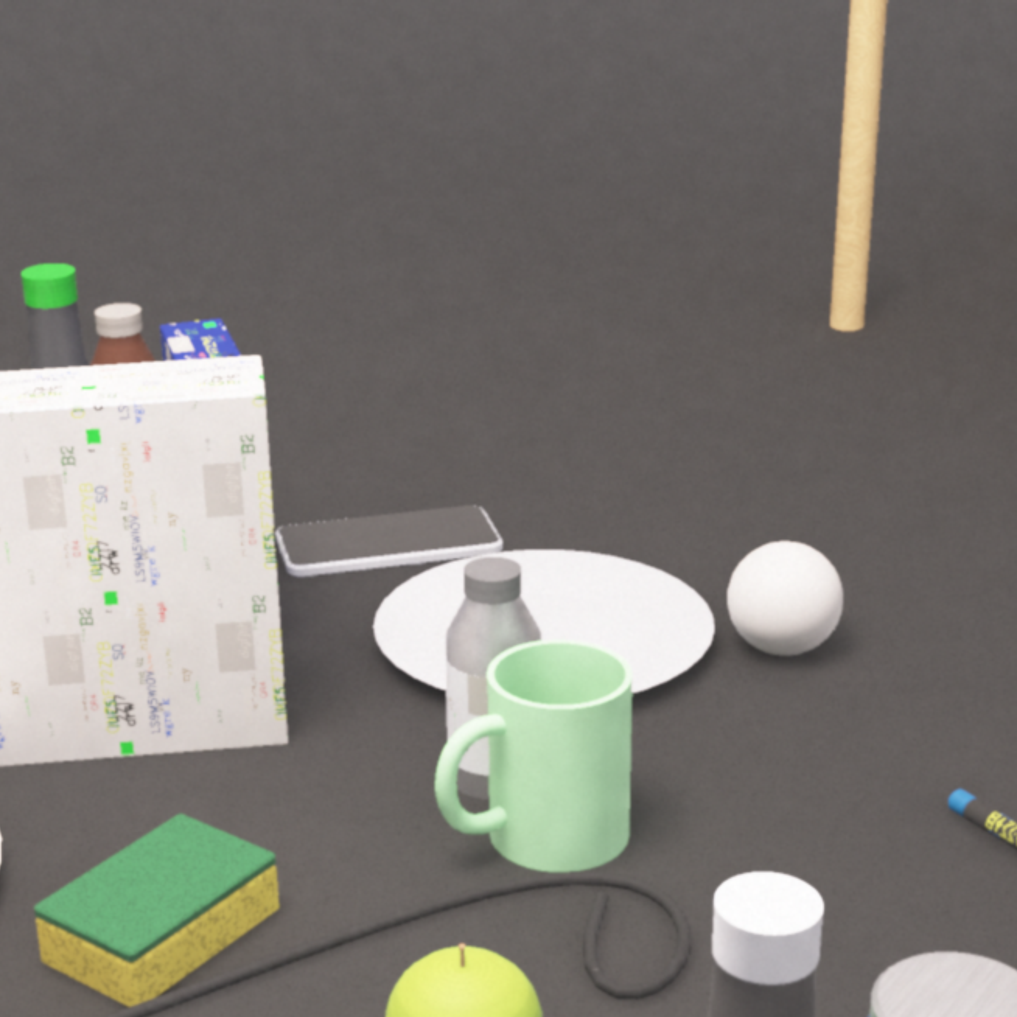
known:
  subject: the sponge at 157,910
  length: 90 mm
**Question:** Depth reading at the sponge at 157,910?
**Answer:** Depth: 761 mm.

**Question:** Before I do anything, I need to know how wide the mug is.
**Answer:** 78 mm

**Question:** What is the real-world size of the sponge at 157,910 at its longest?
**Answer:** It's 90 mm long.

